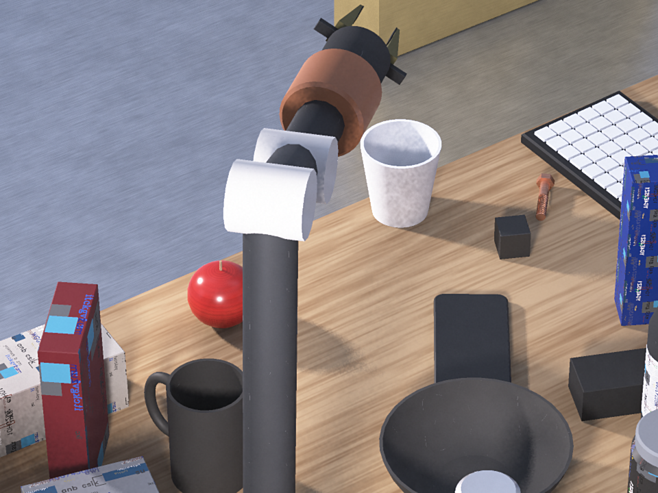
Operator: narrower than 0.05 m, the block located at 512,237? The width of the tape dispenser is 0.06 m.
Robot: Yes
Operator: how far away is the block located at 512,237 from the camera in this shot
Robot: 2.7 m
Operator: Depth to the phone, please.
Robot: 2.61 m
